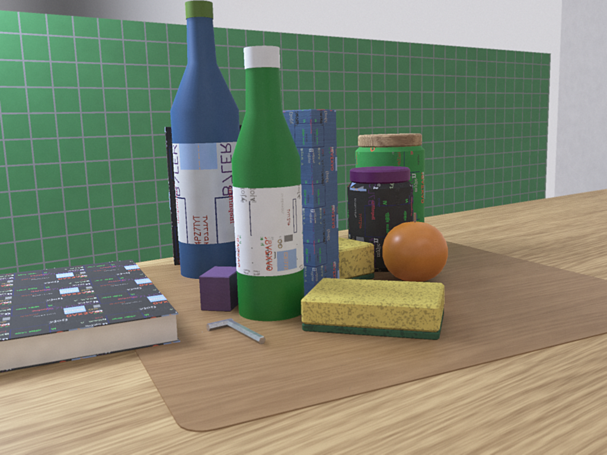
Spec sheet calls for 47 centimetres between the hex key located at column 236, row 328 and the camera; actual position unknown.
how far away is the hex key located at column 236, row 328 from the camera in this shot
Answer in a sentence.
Along the camera's viewing axis, the hex key located at column 236, row 328 is 49.2 centimetres out.

